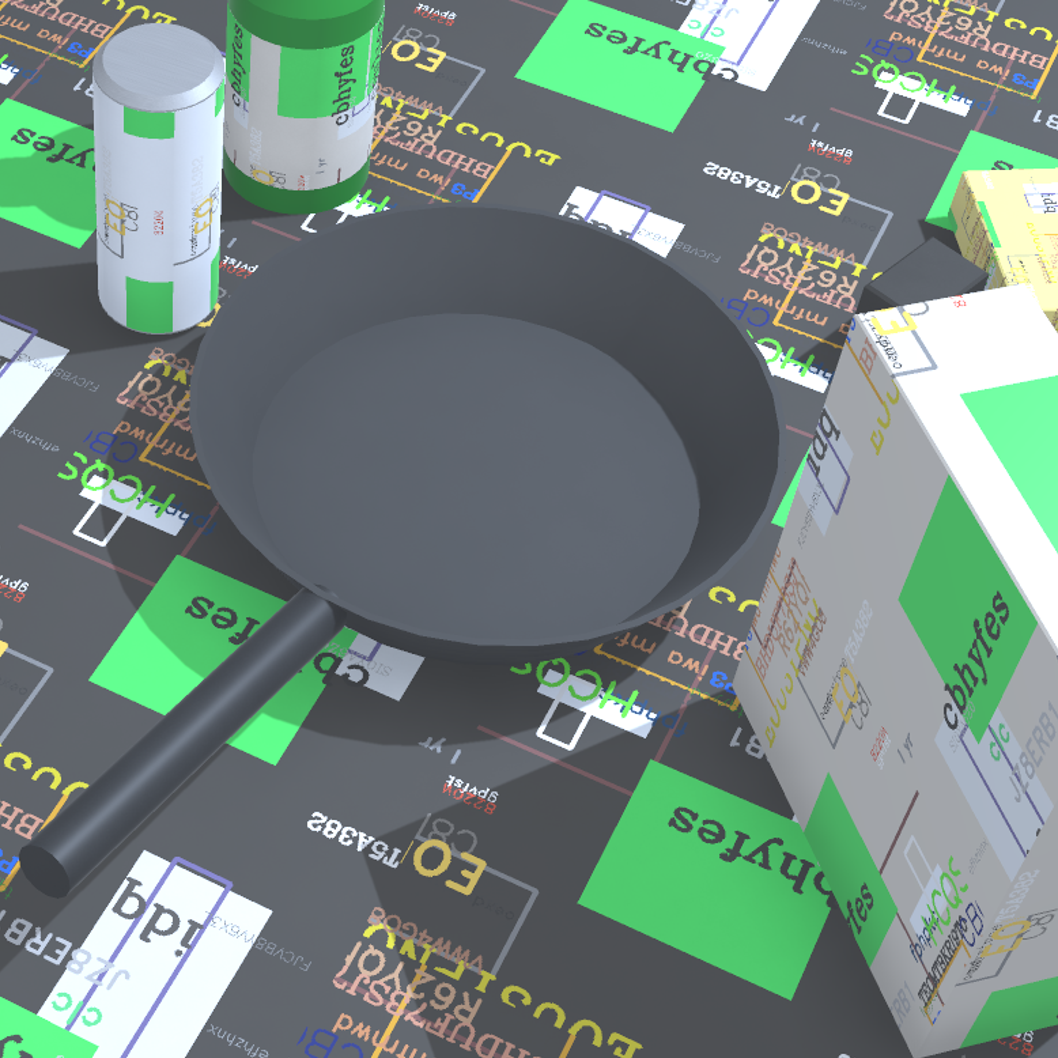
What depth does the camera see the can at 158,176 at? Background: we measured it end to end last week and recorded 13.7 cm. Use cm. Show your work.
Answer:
Actual size = 13.7 cm (from the question)
Opposite edges: (158, 23), (158, 333)
Size in the image = 333 − 23 = 310 px
Focal length ≈ 2360 px
Distance from the camera = focal length × actual size ÷ size in the image = 2360 × 13.7 ÷ 310 = 104.3 cm
